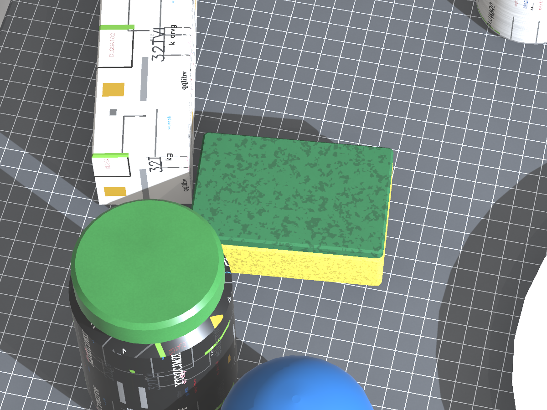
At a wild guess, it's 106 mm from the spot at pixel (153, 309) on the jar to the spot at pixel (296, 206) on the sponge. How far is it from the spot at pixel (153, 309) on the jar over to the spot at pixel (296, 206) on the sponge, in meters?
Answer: 0.124 meters.
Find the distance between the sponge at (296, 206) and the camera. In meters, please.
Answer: 0.905 meters.
